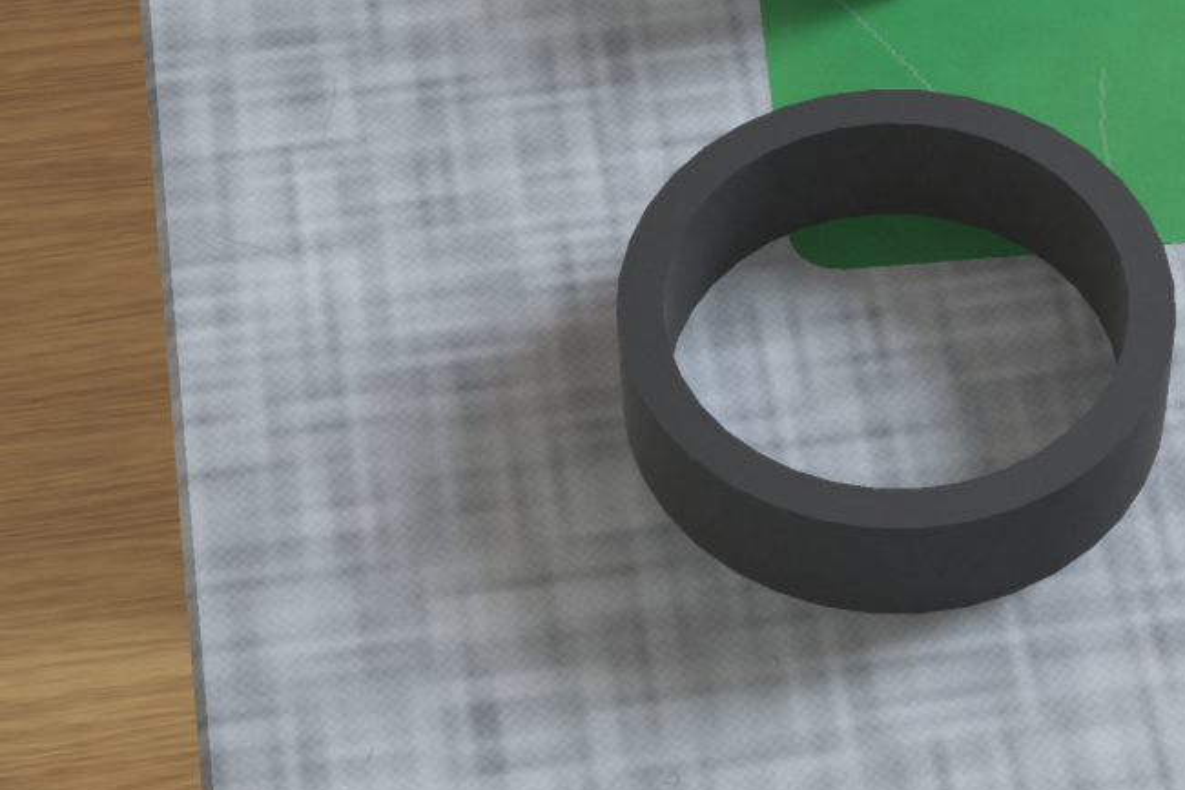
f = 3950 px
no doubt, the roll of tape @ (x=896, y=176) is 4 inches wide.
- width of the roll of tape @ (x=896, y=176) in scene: 4 inches.
